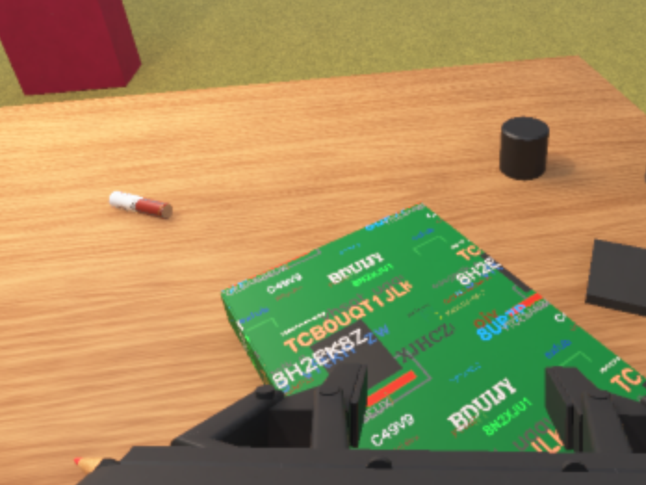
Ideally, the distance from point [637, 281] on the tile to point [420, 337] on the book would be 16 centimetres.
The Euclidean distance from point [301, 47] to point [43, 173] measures 237.3 centimetres.
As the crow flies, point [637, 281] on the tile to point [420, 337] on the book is 12.3 centimetres.
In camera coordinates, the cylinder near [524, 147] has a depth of 34.7 centimetres.
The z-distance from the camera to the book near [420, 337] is 24.9 centimetres.
